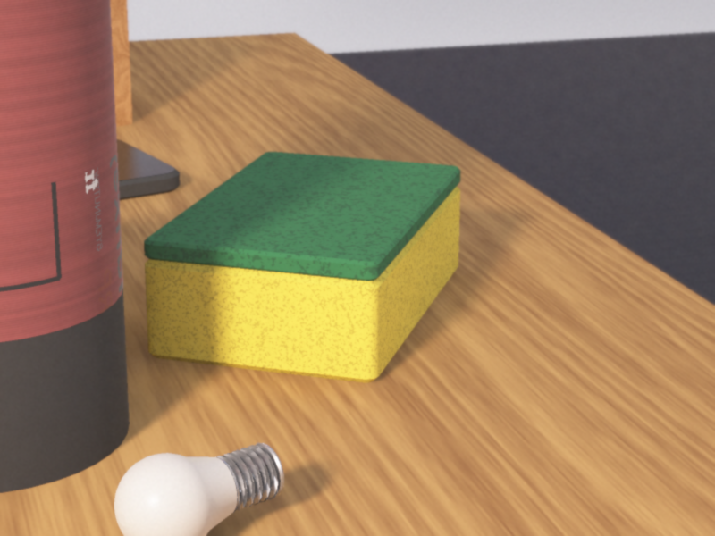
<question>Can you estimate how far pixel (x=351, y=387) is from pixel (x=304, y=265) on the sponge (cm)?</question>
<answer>3.8 centimetres</answer>
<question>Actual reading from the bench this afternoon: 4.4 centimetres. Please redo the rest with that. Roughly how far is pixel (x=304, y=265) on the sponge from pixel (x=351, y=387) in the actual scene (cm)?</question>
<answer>4.4 centimetres</answer>
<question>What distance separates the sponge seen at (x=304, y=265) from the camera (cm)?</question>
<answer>52 centimetres</answer>
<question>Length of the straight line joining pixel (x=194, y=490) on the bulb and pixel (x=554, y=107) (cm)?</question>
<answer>493.4 centimetres</answer>
